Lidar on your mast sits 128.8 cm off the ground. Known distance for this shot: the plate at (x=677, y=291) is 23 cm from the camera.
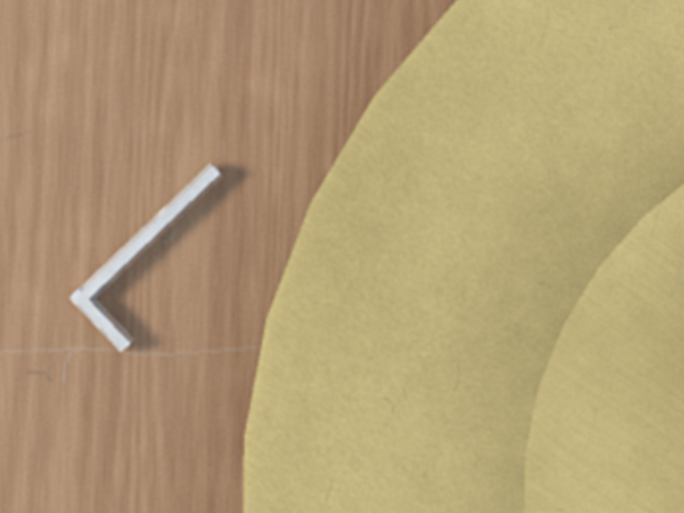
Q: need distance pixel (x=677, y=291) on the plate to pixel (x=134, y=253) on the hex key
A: I get 10.5 cm.
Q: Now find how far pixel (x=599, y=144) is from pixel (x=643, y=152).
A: It comes to 0.9 cm.
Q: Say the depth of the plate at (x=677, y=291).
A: It's 23 cm away.
